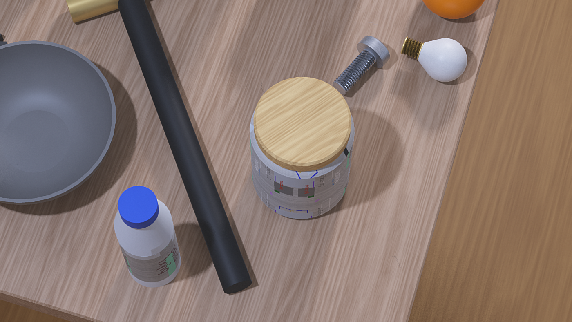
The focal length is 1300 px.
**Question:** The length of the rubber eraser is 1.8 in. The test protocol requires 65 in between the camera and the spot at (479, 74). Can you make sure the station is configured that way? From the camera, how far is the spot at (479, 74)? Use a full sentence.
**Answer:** Along the camera's viewing axis, the spot at (479, 74) is 85.5 in out.

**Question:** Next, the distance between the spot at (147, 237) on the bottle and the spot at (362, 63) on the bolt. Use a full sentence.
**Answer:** The direct distance between the spot at (147, 237) on the bottle and the spot at (362, 63) on the bolt works out to 10.9 in.

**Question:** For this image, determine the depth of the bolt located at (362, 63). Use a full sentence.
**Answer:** Seen from the camera, the bolt located at (362, 63) lies at a depth of 45.6 in.

